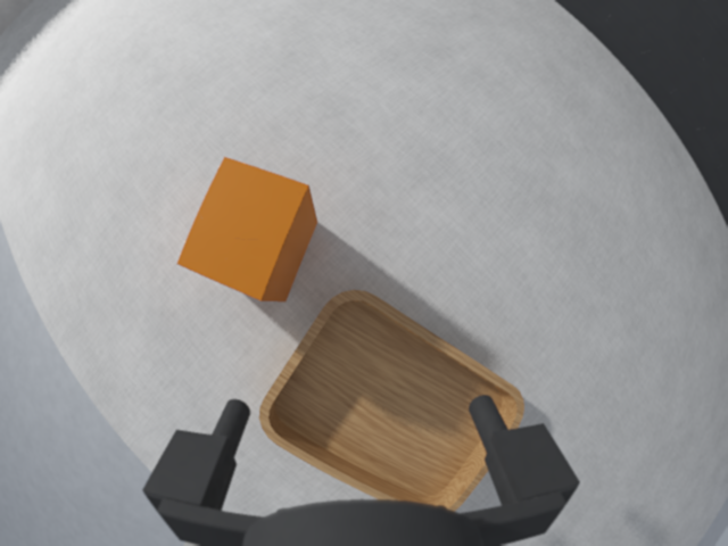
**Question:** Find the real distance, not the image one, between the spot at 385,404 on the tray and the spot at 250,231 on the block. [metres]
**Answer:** 0.179 m.

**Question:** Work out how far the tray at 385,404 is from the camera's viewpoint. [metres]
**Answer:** 0.266 m.

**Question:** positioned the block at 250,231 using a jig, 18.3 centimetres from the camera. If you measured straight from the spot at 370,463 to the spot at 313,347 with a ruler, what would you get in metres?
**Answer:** 0.117 m.

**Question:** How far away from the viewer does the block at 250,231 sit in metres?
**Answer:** 0.183 m.

